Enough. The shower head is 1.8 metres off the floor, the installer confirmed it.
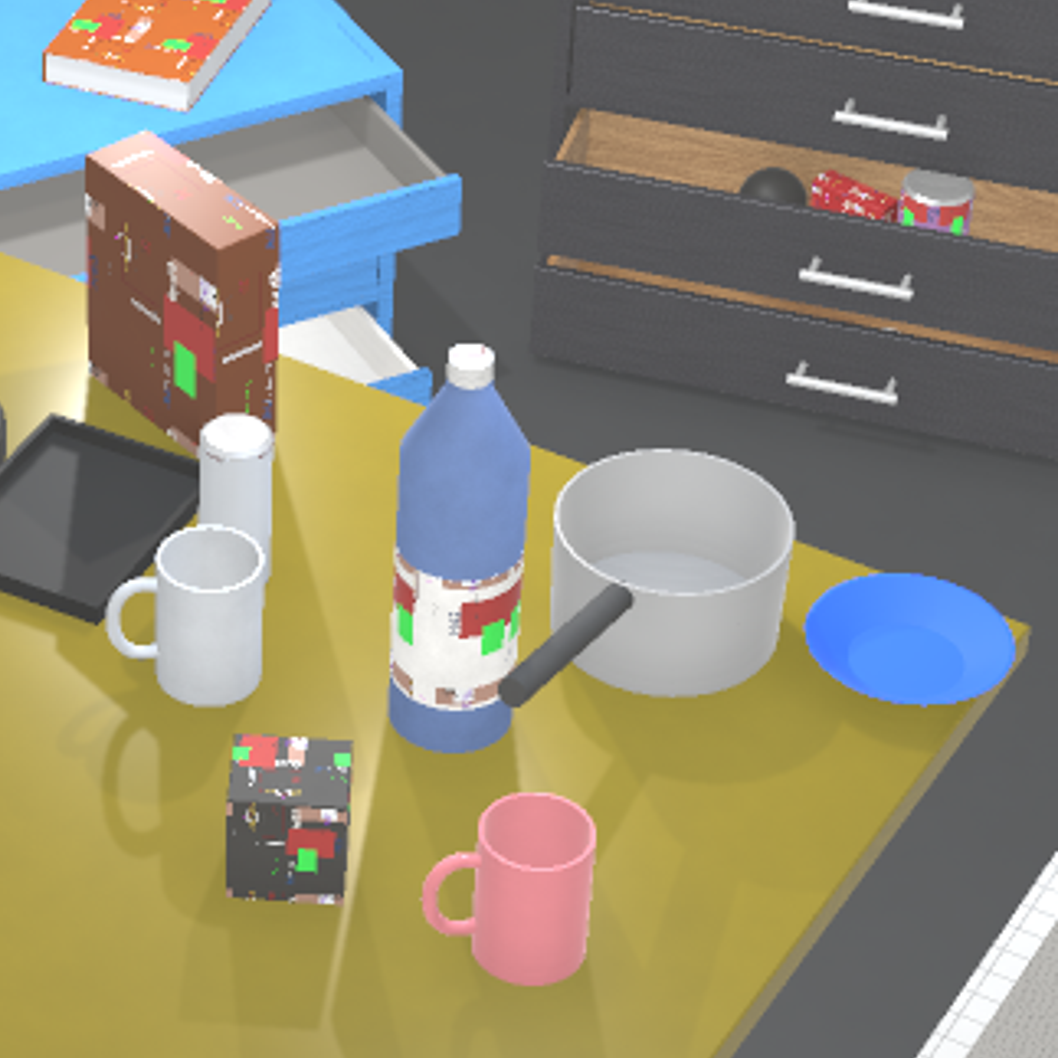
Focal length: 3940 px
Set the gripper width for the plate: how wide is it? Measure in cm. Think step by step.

Depth ≈ 282.2 cm
Edges: (807, 638), (1010, 638)
Size in pixels = 1010 - 807 = 203 px
True size = depth * size in pixels / focal length = 282.2 * 203 / 3940 = 14.5 cm
